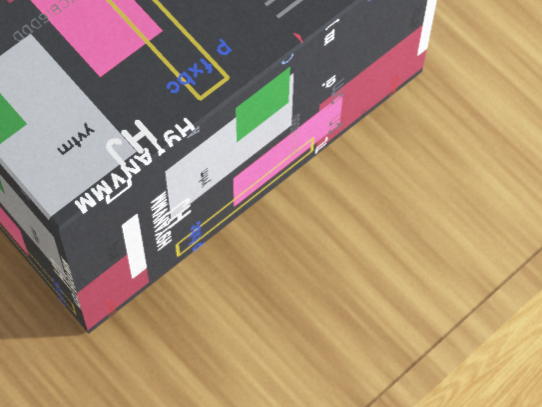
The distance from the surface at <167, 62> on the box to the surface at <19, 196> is 5 centimeters.
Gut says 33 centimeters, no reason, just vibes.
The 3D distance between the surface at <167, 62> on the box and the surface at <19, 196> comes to 5 centimeters.
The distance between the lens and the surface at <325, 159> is 47 centimeters.
